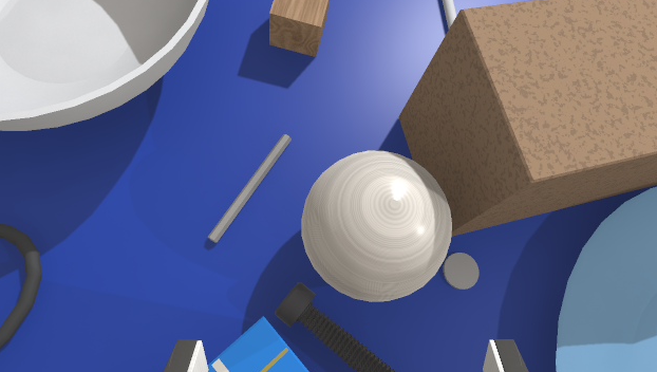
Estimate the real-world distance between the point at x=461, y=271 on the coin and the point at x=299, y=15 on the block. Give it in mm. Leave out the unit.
159
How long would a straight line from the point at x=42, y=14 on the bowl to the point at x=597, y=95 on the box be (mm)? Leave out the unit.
276
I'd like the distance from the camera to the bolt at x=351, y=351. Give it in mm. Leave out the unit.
214
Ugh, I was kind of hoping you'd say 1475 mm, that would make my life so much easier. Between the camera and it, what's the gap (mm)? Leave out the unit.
214
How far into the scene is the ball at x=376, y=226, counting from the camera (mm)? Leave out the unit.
179
